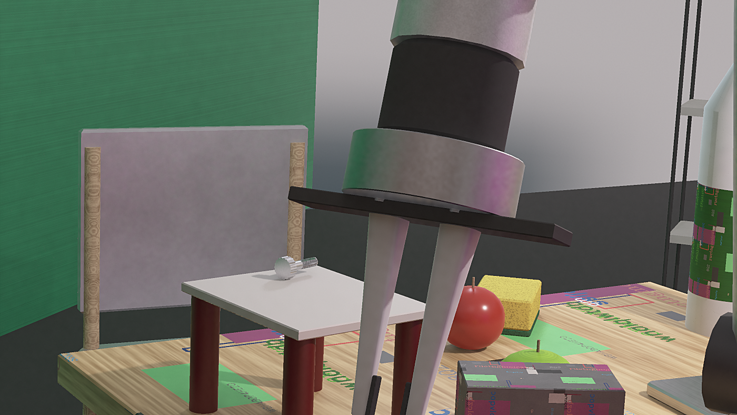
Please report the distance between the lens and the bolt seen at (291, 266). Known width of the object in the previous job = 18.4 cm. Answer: roughly 120.7 cm
